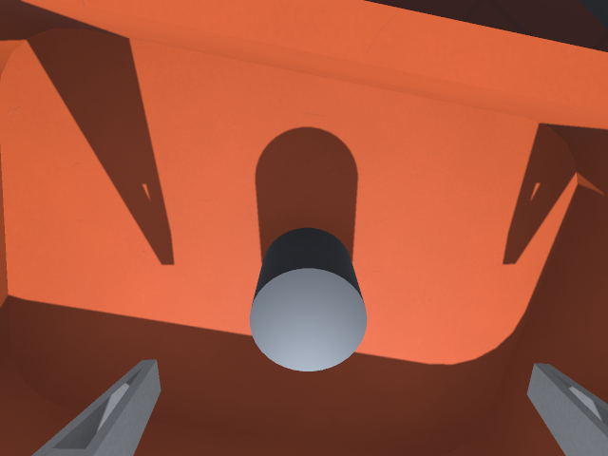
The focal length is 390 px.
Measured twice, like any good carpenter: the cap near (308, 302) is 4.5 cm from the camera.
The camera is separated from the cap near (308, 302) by 4.5 cm.
